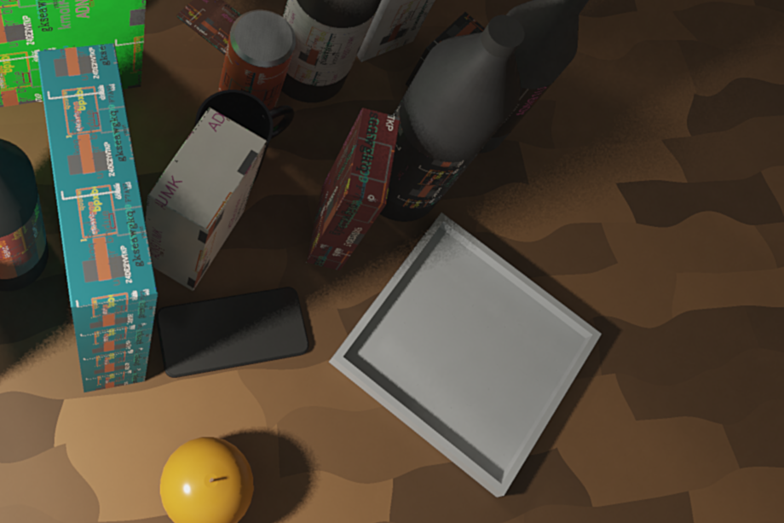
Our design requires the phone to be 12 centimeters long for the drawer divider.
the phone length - 14 centimeters
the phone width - 7 centimeters
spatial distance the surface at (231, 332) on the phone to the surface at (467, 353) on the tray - 24 centimeters
